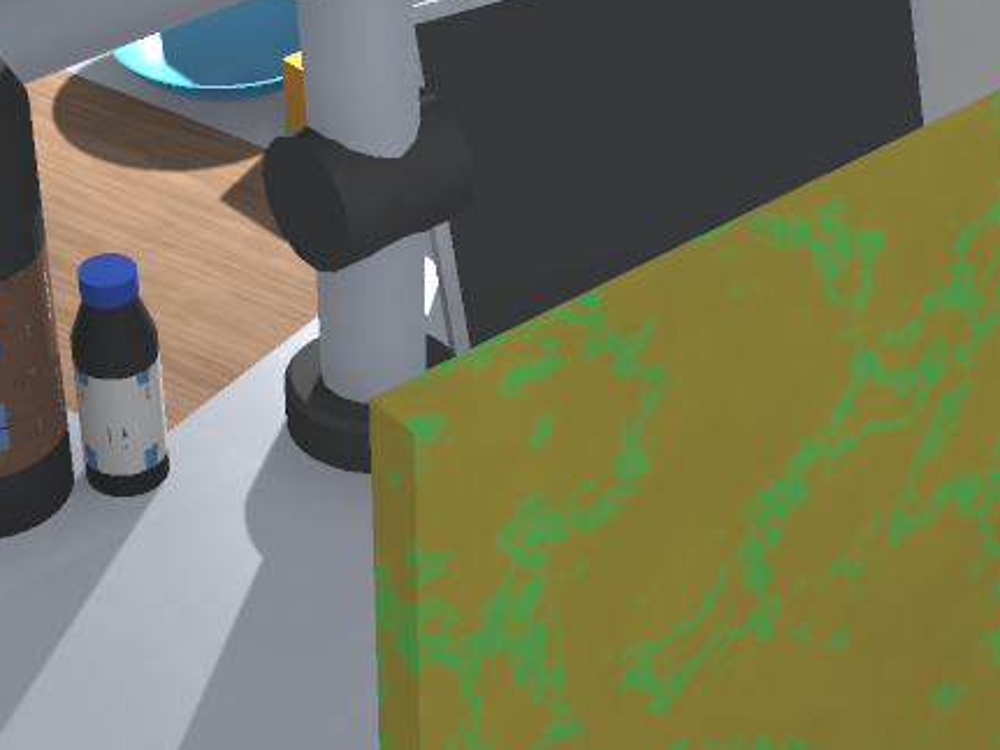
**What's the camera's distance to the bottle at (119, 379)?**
1200 millimetres

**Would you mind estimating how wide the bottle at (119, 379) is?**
43 millimetres

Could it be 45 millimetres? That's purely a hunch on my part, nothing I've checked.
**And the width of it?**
43 millimetres

